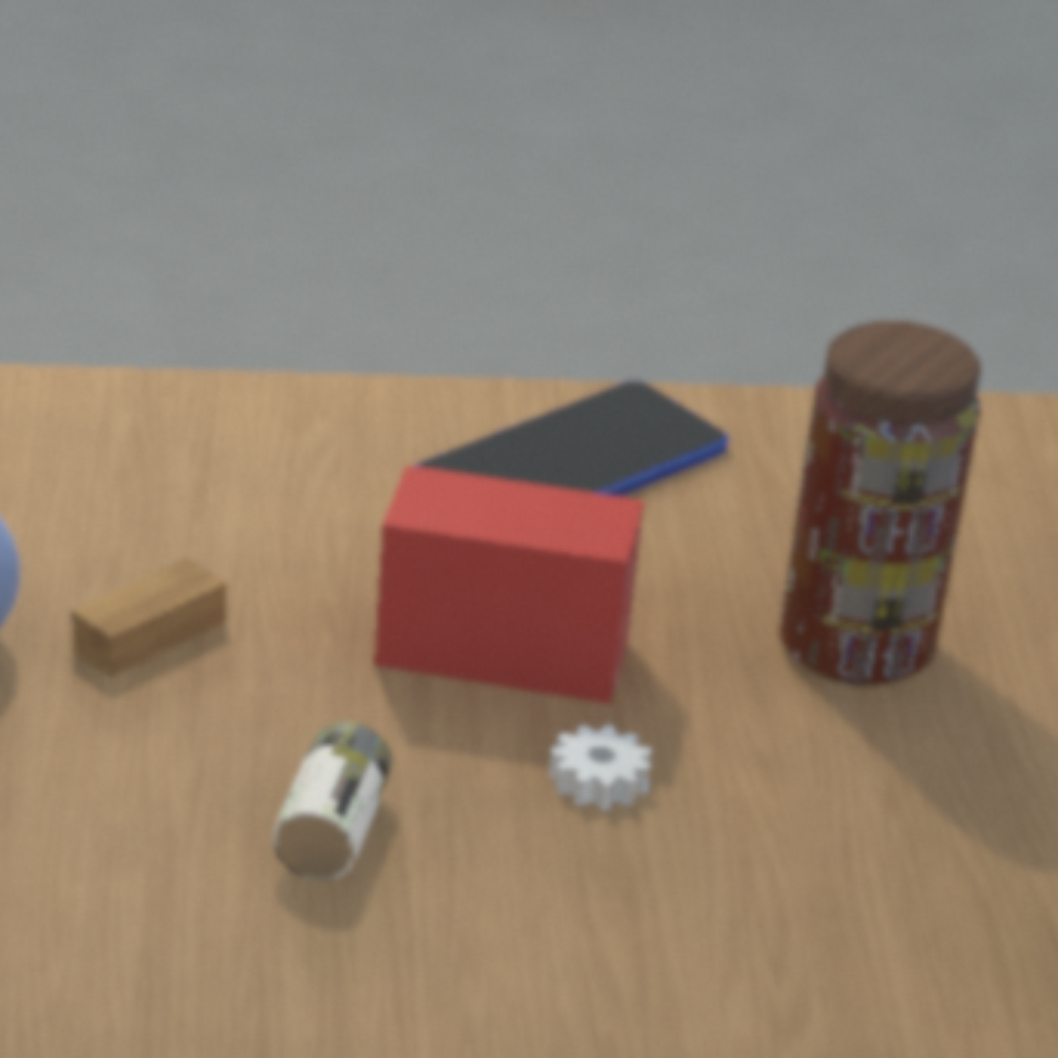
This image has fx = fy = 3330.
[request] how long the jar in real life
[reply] Roughly 0.5 ft.
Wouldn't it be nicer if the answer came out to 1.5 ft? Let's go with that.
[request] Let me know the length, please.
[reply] Roughly 0.5 ft.
